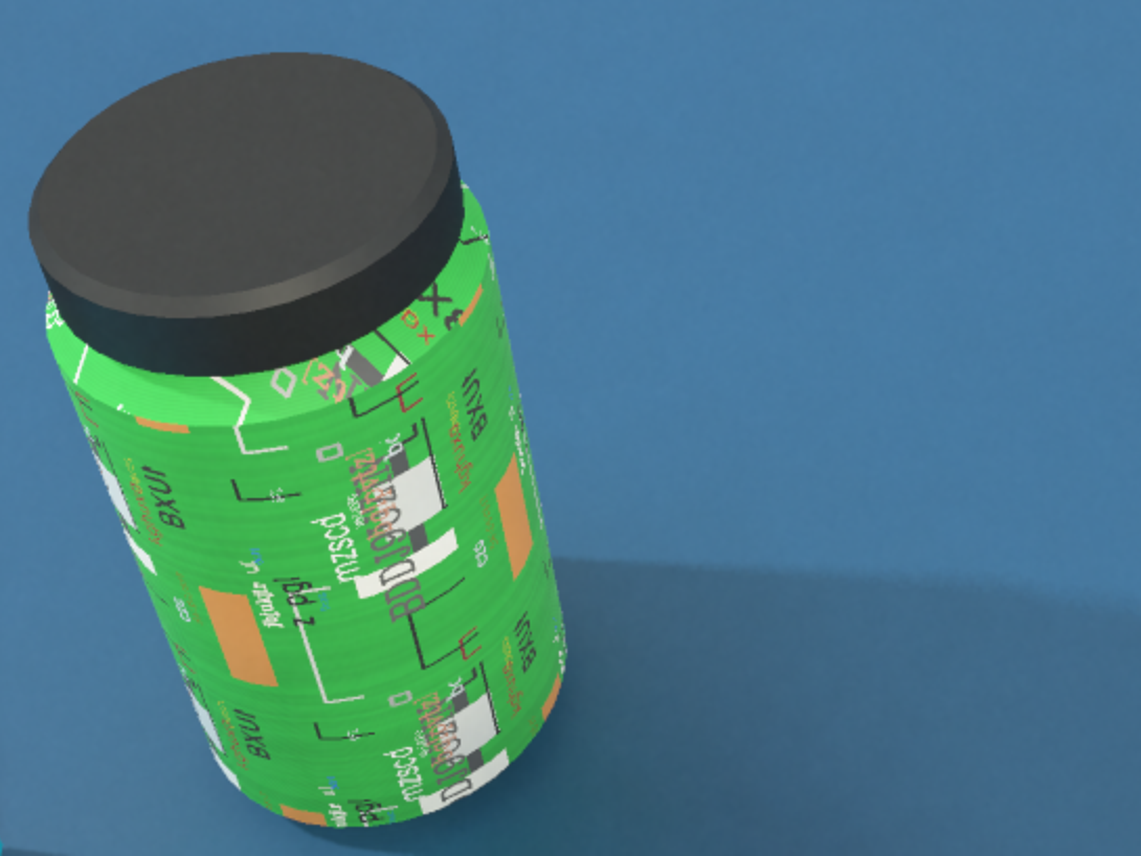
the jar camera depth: 27.1 cm
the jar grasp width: 6.2 cm
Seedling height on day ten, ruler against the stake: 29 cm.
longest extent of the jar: 13.1 cm
